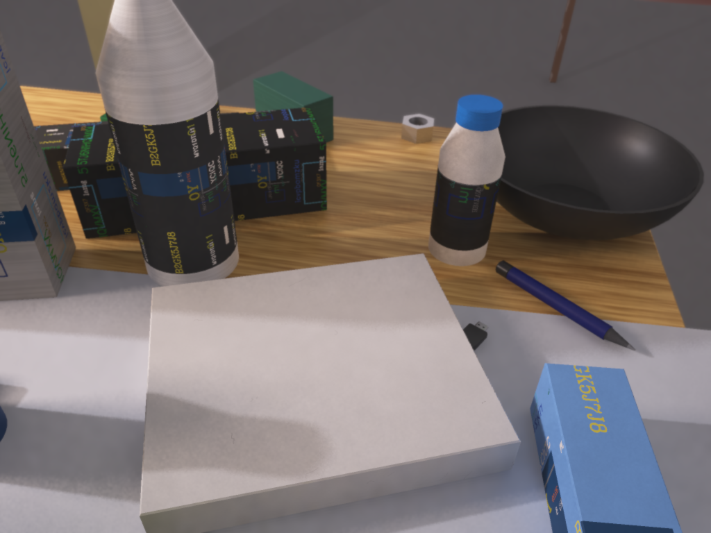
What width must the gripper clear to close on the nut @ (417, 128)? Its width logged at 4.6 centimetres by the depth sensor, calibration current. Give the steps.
Physical span ≈ 4.6 cm (from the question)
No estimate is needed, so the answer is 4.6 cm.
